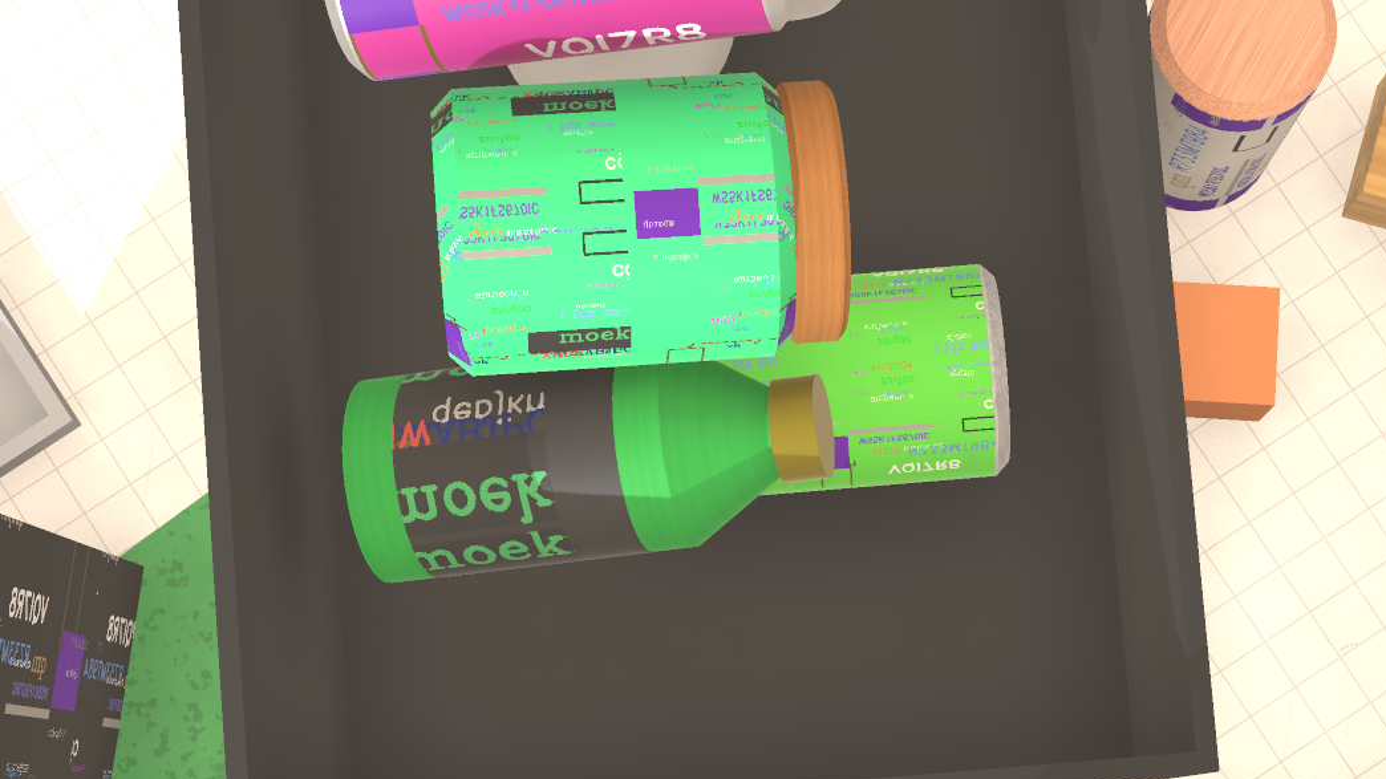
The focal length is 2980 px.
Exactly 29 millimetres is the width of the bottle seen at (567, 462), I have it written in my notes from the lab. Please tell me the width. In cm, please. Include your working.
Real span = 2.9 cm (your figure)
So the width is 2.9 cm.
